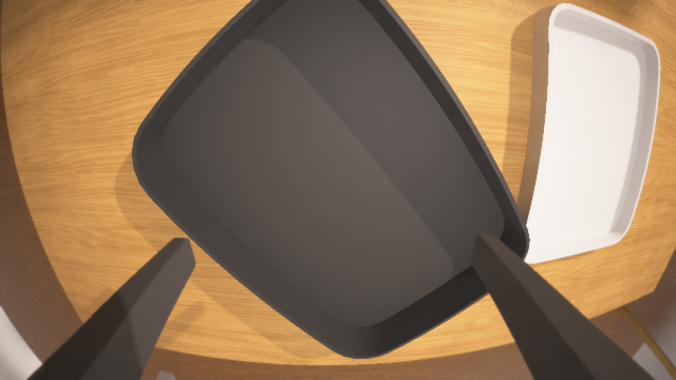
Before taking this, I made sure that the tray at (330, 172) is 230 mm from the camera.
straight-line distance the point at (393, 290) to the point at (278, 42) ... 244 mm
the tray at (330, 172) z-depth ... 230 mm
